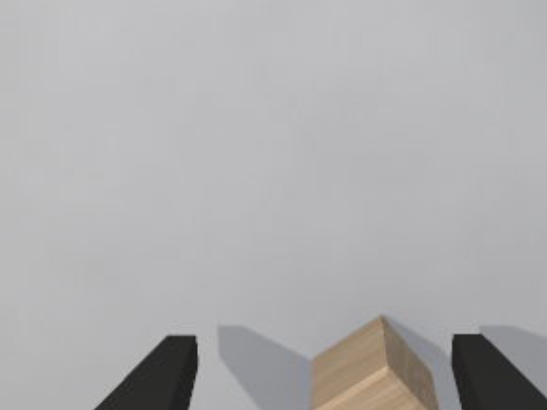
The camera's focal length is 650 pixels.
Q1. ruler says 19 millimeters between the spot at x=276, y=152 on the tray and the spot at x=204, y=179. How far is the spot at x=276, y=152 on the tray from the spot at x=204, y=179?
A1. 19 millimeters.

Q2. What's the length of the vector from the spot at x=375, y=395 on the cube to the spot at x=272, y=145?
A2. 63 millimeters.

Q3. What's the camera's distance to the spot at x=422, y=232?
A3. 161 millimeters.

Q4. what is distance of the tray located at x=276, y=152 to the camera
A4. 155 millimeters.

